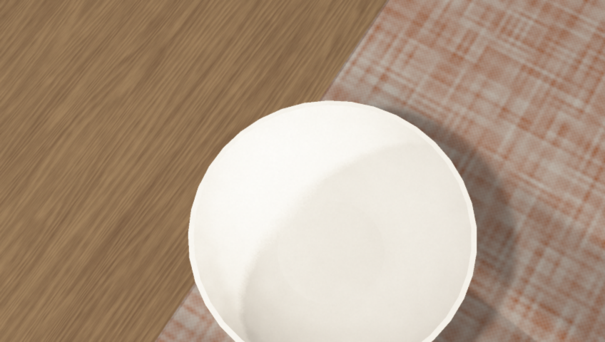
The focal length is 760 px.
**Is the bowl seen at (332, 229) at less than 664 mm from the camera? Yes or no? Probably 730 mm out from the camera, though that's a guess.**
yes

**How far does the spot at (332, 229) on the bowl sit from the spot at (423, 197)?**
roughly 60 mm

